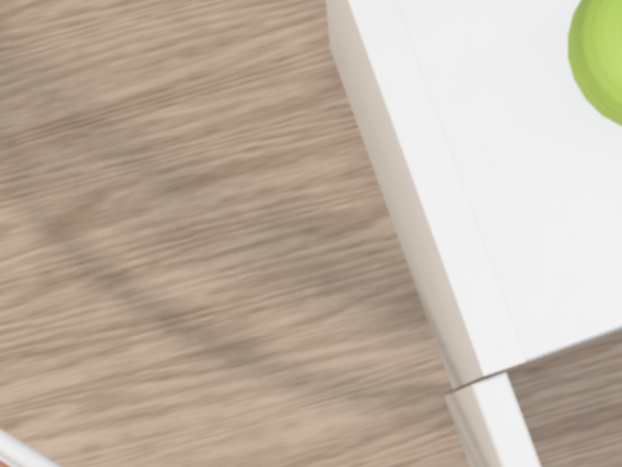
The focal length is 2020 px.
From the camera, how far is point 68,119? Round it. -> approximately 106 cm
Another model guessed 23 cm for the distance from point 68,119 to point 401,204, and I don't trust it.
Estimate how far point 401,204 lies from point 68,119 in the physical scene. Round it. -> approximately 22 cm
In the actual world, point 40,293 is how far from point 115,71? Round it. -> approximately 12 cm
